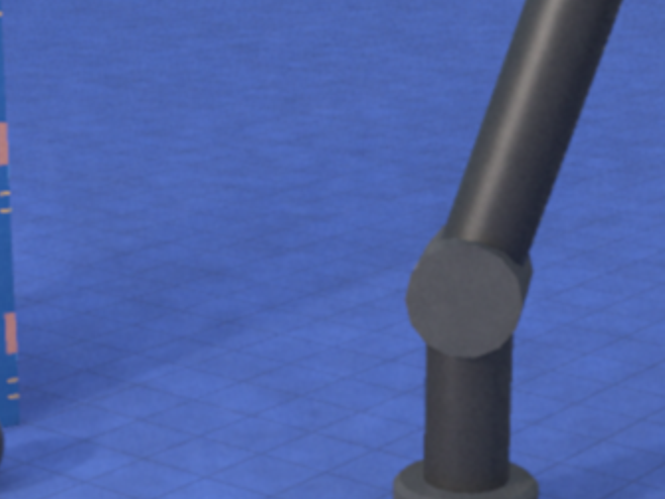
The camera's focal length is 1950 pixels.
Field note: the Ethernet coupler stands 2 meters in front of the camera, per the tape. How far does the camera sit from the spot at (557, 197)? 2.181 meters
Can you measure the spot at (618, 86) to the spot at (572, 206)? 0.801 meters
